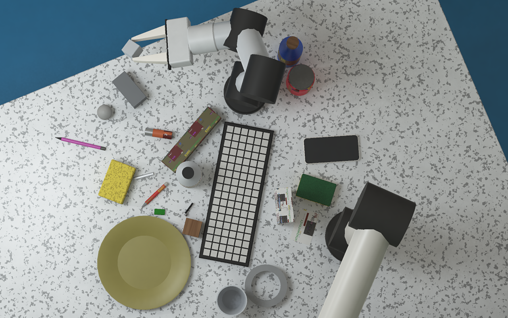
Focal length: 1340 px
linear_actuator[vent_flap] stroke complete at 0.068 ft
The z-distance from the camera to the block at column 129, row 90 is 11.3 ft.
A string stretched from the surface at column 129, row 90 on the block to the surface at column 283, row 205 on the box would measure 1.7 ft.
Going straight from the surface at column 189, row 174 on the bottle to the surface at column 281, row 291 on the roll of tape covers 1.3 ft.
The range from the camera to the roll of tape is 11.3 ft.
